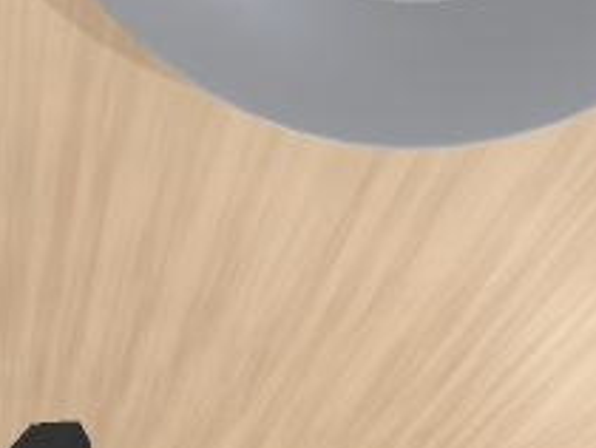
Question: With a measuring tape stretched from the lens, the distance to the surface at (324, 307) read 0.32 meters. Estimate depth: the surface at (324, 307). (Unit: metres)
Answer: 0.32 meters.

